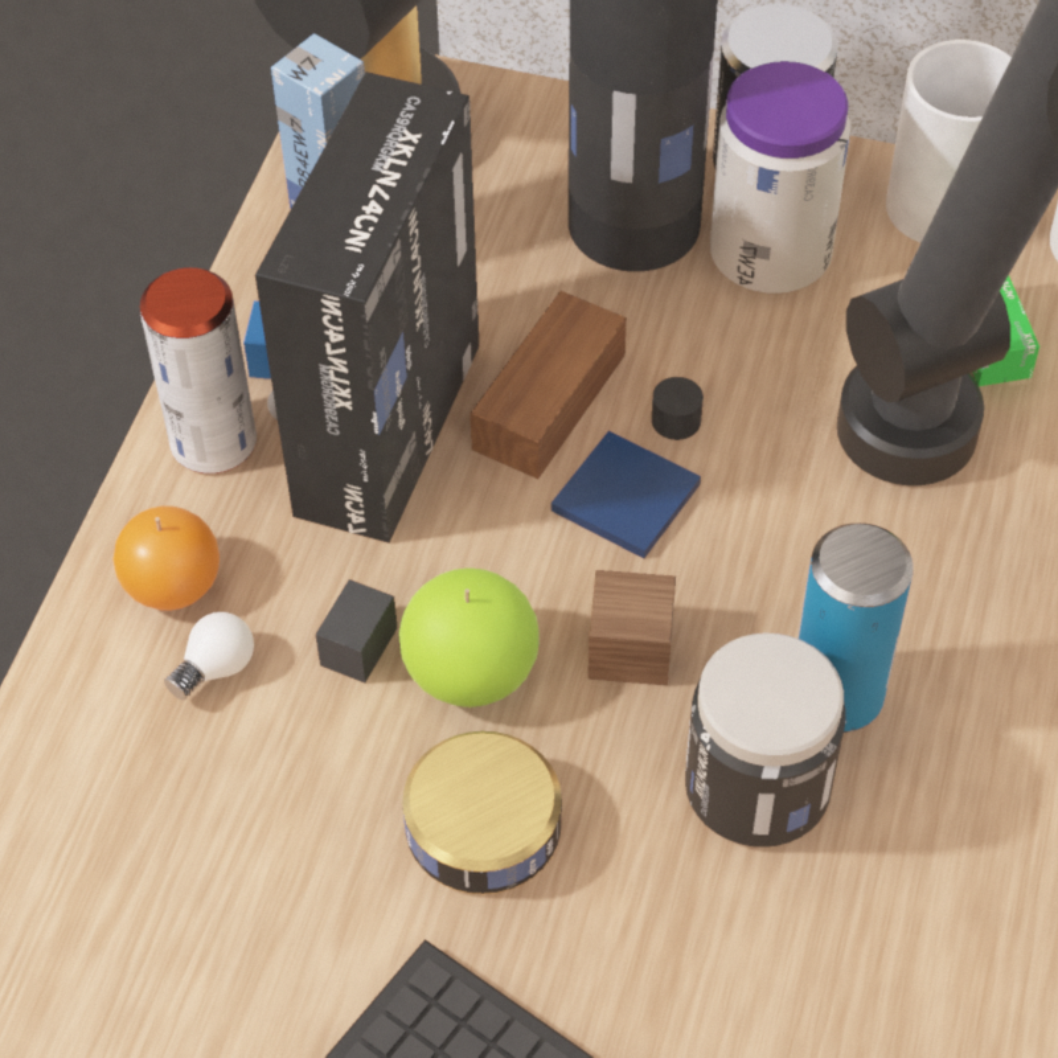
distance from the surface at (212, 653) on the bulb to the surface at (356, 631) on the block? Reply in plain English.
Straight-line distance, the surface at (212, 653) on the bulb to the surface at (356, 631) on the block: 8 centimetres.
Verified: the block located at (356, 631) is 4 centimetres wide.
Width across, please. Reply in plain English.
The physical width of the block located at (356, 631) comes out to 4 centimetres.
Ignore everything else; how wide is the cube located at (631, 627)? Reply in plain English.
The span of the cube located at (631, 627) from edge to edge is 5 centimetres.
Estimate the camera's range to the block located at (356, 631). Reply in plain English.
The range from the camera to the block located at (356, 631) is 135 centimetres.
